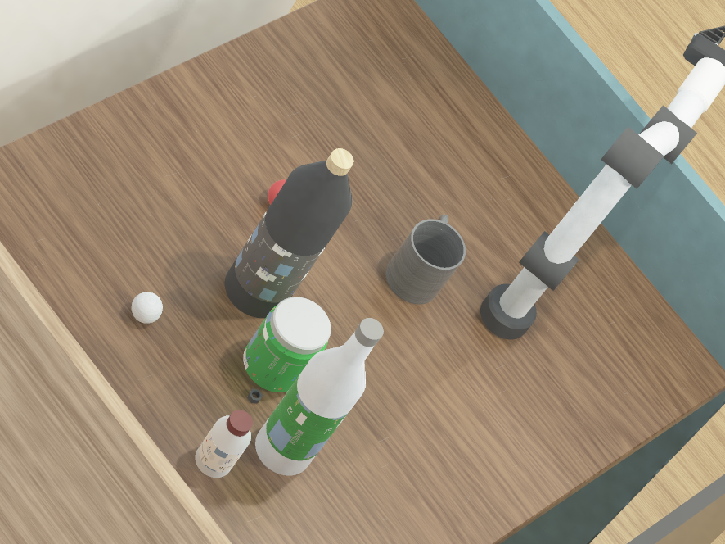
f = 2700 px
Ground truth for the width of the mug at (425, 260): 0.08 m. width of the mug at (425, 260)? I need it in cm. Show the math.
Actual size ≈ 8.0 cm, as given
Answer: 8.0 cm
